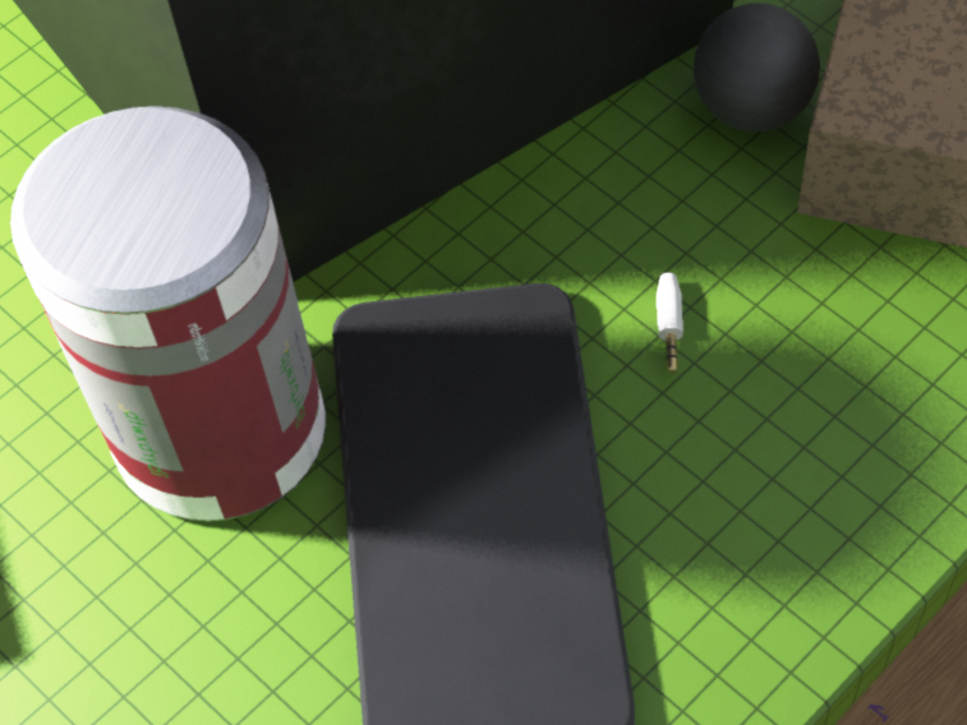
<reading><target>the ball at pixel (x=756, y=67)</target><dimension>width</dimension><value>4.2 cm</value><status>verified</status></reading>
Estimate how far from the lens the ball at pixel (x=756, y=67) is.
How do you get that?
True span = 4.2 cm (as stated)
Edge pixels: (694, 67), (819, 67)
Span in pixels = 819 − 694 = 125 px
Focal length ≈ 1870 px
Depth = focal length × true span ÷ span in pixels = 1870 × 4.2 ÷ 125 = 62.8 cm
